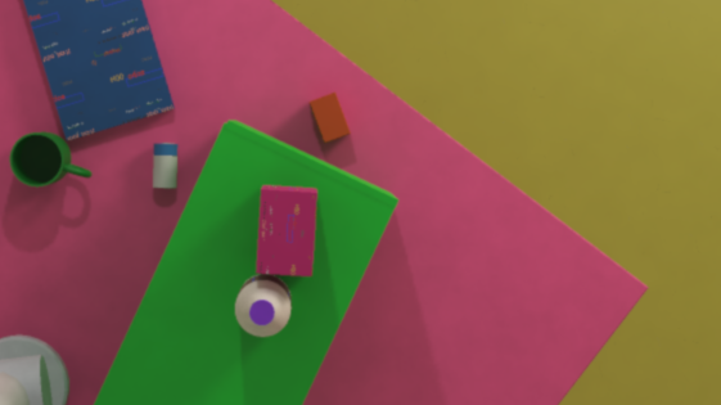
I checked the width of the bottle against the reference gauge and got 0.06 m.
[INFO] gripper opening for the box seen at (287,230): 0.06 m
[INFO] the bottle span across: 0.06 m
